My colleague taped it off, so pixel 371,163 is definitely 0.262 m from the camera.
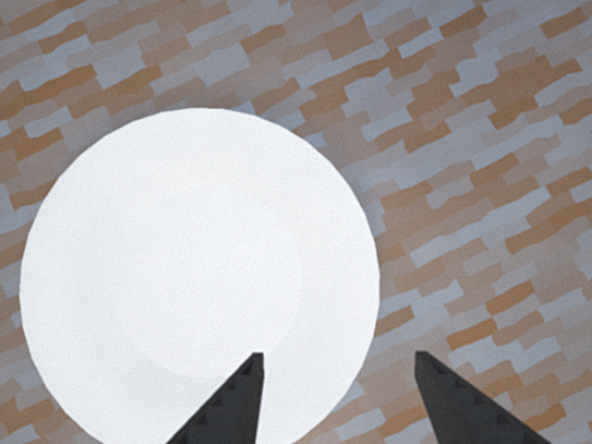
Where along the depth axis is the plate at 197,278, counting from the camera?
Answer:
0.256 m
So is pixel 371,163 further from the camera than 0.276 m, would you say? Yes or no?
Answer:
No
